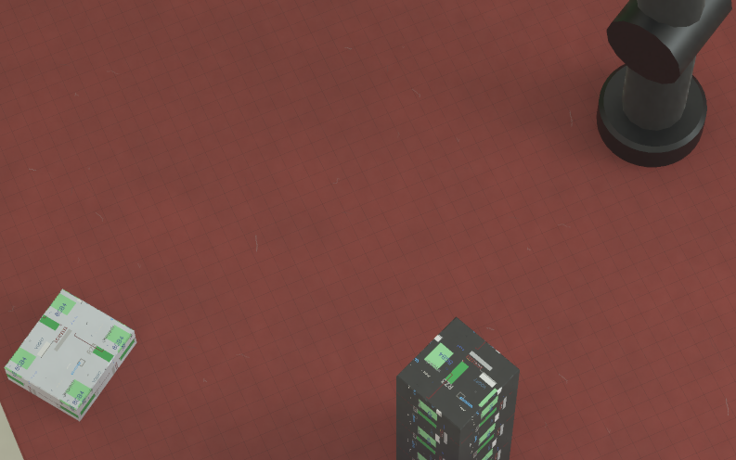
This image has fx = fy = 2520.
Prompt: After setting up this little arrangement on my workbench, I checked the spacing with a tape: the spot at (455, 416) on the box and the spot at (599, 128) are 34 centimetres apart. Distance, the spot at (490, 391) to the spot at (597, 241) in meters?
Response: 0.26

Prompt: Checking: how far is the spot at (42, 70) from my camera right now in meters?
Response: 1.82

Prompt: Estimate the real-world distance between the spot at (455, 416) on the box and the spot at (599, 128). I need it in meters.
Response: 0.34

